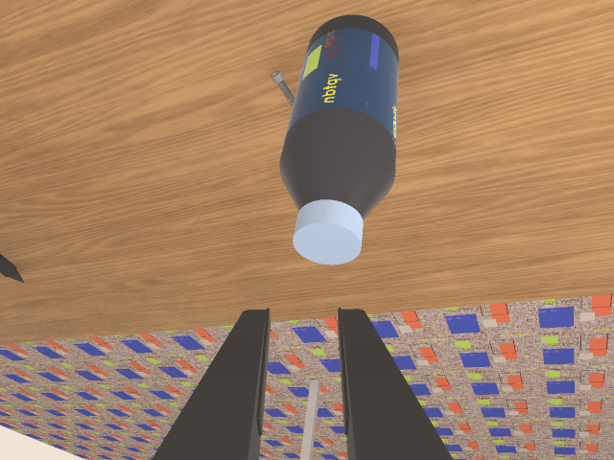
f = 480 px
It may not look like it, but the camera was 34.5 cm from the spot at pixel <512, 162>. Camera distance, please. The z-distance from the camera to the spot at pixel <512, 162> is 34.5 cm.
